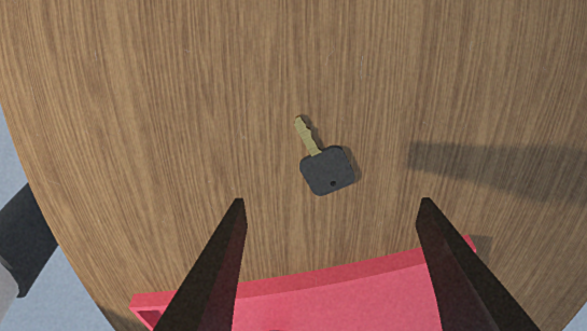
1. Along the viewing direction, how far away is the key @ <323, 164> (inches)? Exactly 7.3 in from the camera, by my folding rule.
7.3 in.
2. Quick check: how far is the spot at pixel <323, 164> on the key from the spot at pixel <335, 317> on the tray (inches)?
Approx. 6.3 in.
